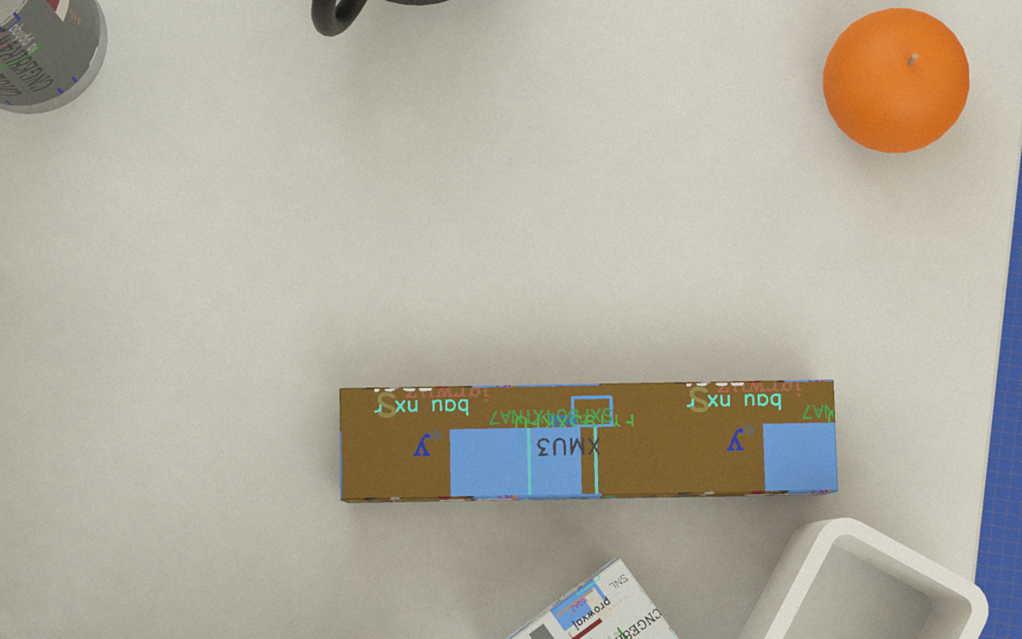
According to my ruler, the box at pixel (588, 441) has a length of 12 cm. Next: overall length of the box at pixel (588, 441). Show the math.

Real span ~ 12.0 cm (from the question)
There's nothing to calculate: the length is 12.0 cm.
